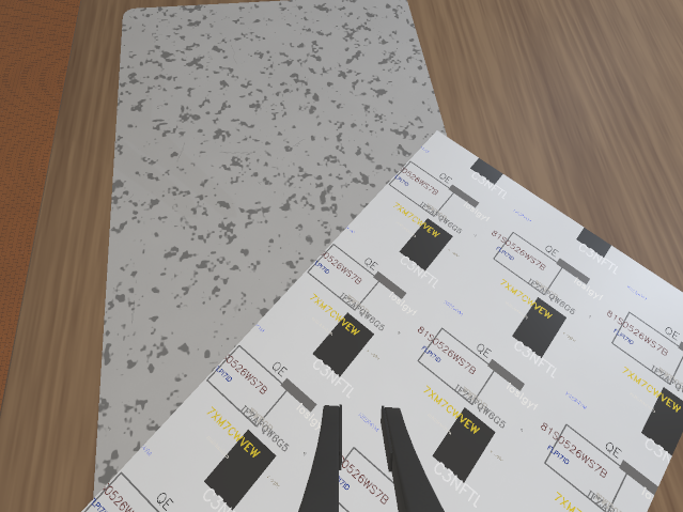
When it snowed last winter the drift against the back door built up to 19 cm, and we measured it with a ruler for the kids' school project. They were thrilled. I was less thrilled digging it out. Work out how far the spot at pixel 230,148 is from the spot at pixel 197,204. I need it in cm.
Just about 4.6 cm.
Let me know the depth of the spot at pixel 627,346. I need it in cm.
Maybe 24.7 cm.
